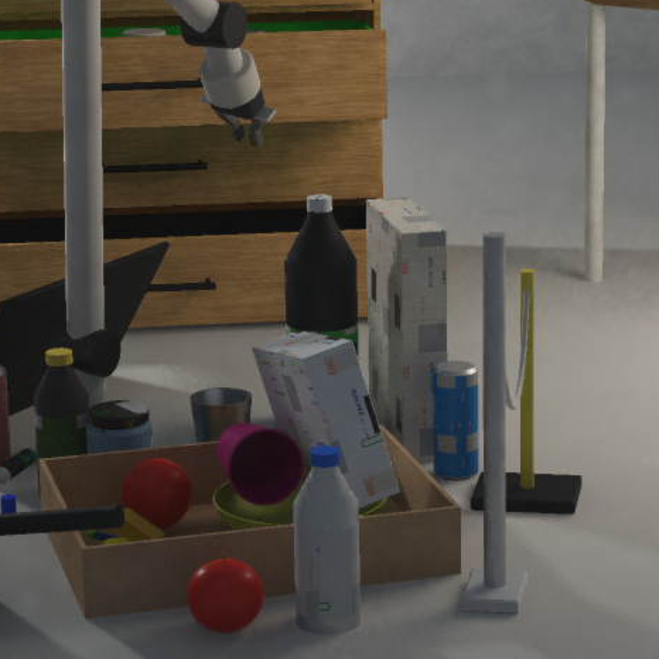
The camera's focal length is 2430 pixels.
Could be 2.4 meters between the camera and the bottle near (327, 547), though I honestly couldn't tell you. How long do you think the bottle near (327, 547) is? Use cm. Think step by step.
Depth ~ 240.2 cm
Endpoints: (324, 446), (328, 634)
Apparent span = sqrt((328 - 324)**2 + (634 - 446)**2) = 188 px
Actual span = depth * apparent span / focal length = 240.2 * 188 / 2430 = 18.6 cm
